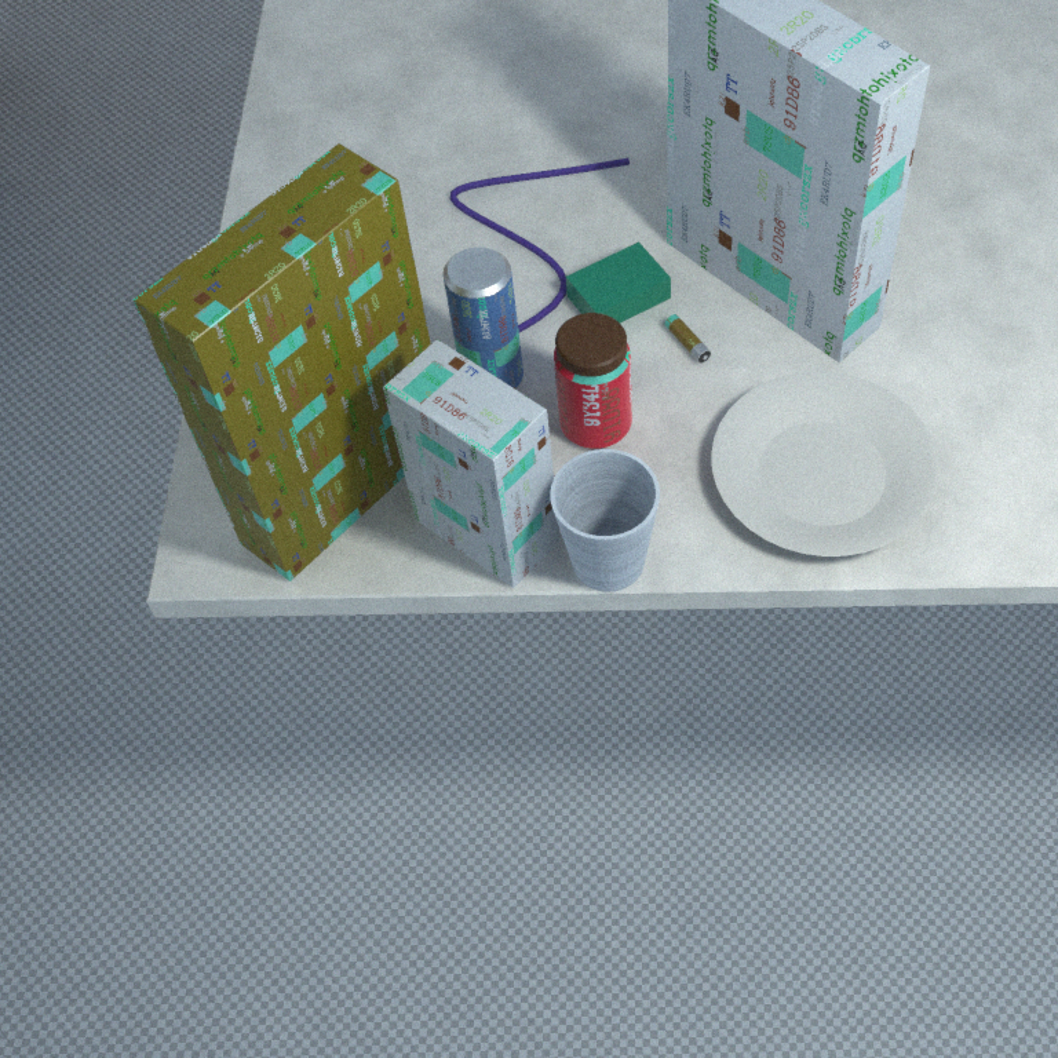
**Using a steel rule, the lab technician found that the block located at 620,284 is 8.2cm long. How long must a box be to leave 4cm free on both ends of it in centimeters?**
16.2cm

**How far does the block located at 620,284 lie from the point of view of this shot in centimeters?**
127.4cm

